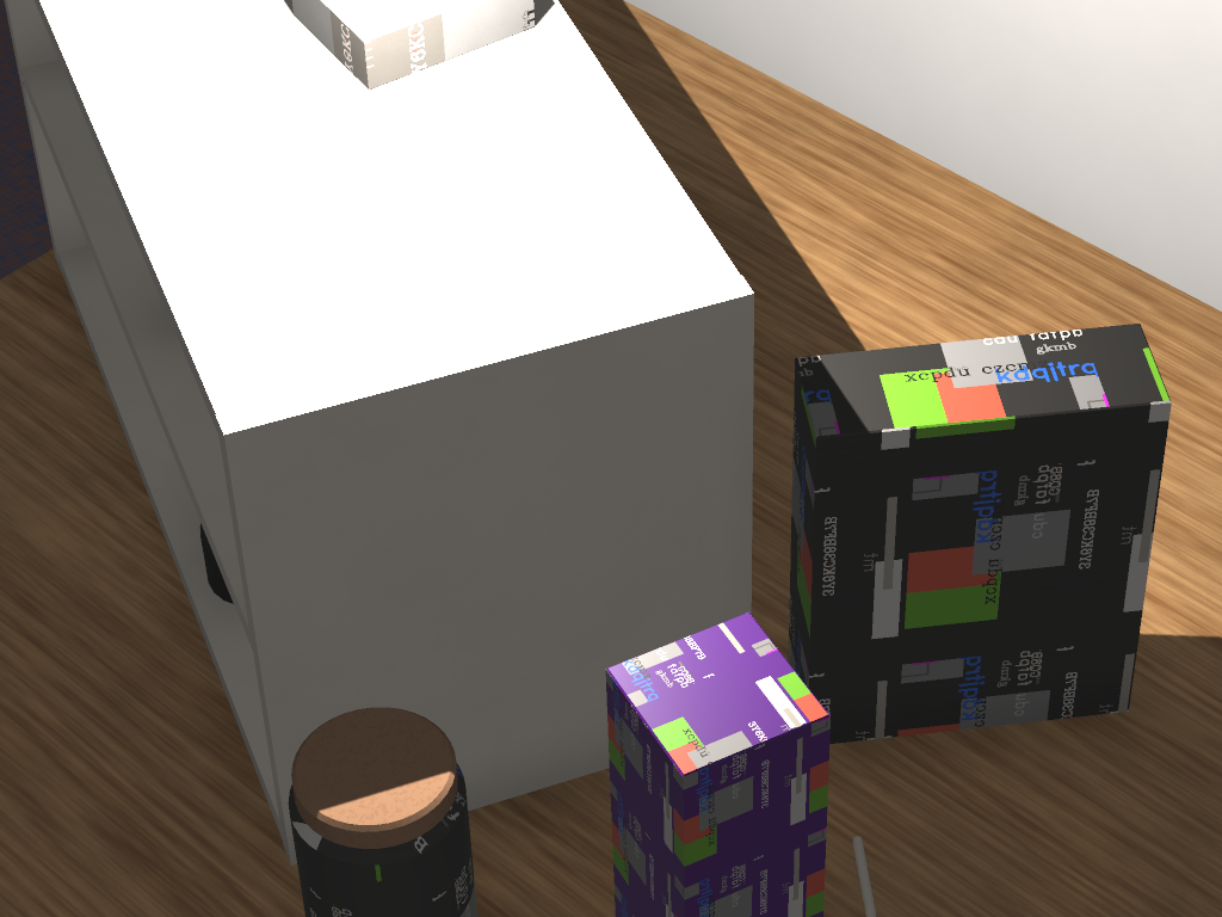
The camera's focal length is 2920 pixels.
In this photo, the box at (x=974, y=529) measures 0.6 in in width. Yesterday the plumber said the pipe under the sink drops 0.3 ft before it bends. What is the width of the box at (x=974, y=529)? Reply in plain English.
About 0.6 ft, going by the photo. Is 0.6 in a typo?
